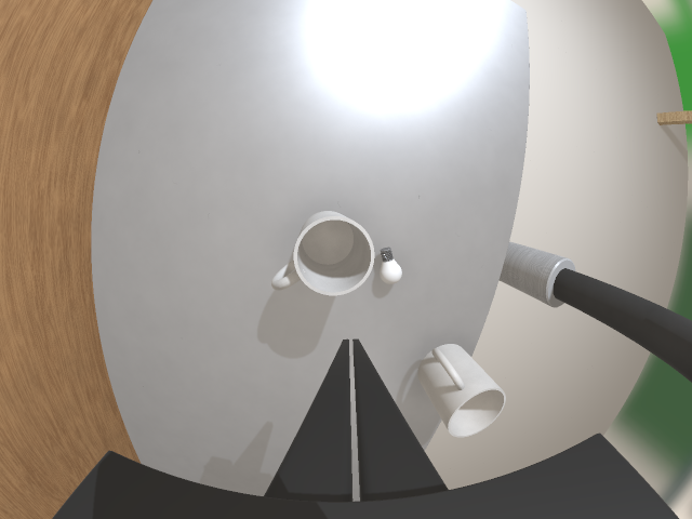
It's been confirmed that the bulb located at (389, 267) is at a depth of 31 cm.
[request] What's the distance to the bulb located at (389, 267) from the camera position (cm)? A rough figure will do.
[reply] 31 cm
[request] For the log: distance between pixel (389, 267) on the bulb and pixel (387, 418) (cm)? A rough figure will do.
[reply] approximately 24 cm
